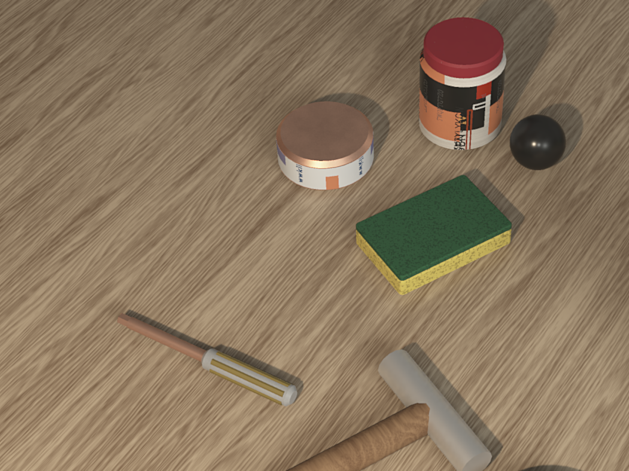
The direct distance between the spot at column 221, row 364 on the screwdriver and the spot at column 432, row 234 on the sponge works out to 209mm.
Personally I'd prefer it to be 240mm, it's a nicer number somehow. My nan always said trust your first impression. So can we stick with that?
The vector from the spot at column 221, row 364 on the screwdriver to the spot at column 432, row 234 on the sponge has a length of 209mm.
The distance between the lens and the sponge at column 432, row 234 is 1128mm.
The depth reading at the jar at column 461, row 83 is 1167mm.
